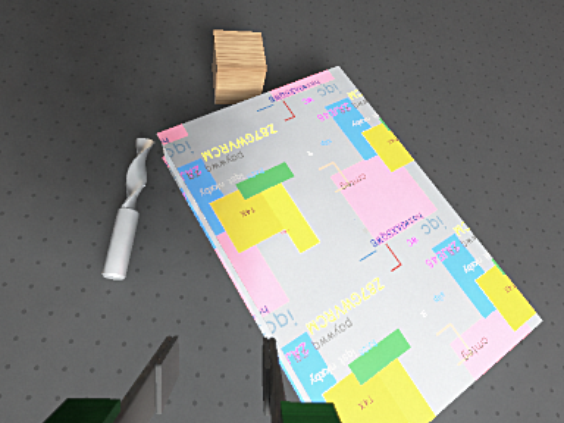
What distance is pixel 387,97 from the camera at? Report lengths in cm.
28.8

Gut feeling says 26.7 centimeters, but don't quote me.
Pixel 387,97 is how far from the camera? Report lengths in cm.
28.8

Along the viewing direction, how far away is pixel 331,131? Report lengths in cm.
22.3

